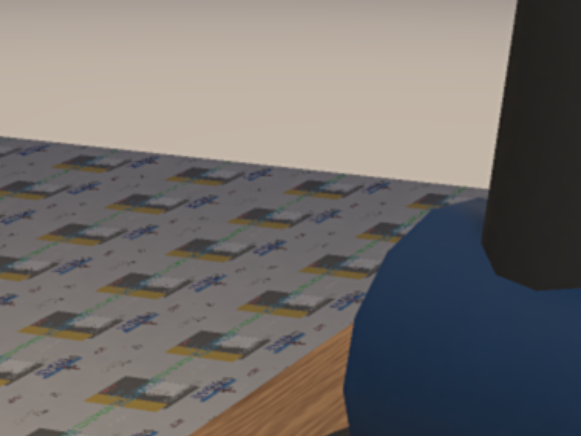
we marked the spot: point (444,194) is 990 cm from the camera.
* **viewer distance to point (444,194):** 990 cm
